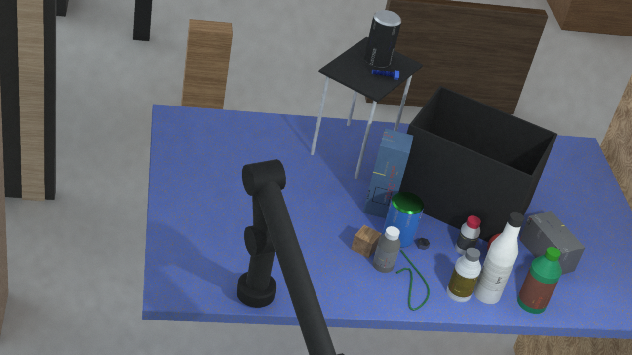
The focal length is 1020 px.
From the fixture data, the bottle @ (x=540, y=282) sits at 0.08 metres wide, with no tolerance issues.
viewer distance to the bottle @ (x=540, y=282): 2.72 metres
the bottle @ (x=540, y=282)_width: 0.08 metres
